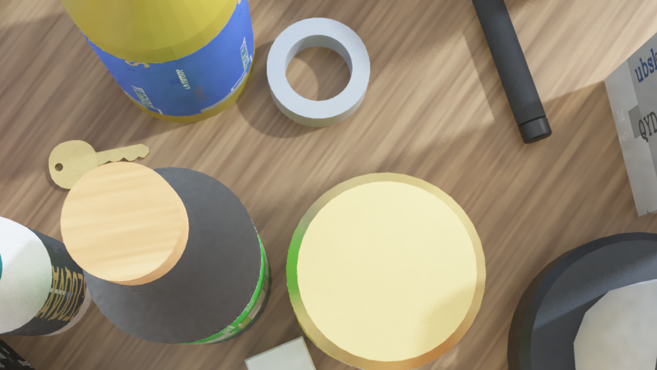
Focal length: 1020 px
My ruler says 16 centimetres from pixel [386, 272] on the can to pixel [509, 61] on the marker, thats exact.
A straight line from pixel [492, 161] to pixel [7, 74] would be 24 centimetres long.
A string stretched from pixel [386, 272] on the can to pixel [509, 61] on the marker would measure 16 centimetres.
